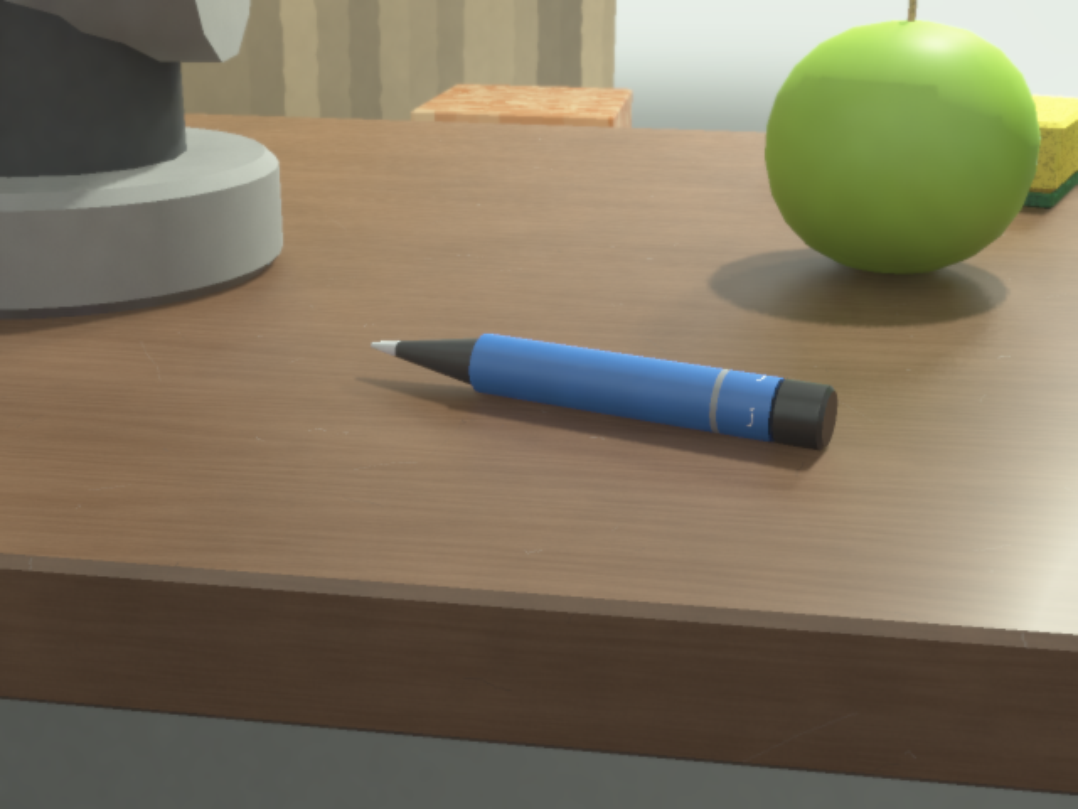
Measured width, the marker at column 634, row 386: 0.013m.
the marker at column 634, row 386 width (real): 0.013m.
